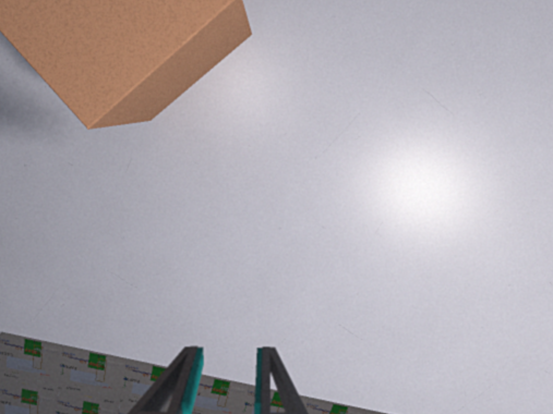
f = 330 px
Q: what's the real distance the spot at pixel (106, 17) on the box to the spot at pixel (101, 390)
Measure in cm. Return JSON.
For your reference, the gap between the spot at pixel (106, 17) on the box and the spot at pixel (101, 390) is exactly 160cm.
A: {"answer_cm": 160}
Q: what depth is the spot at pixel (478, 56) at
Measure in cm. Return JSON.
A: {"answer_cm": 23.9}
